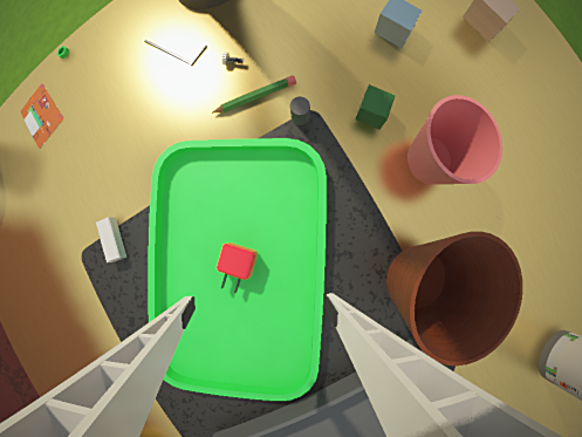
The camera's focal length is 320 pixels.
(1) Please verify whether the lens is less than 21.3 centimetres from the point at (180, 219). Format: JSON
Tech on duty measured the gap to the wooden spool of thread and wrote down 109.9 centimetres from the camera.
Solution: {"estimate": false}
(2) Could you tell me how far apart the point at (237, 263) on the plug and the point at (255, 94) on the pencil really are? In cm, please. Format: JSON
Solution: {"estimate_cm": 16}
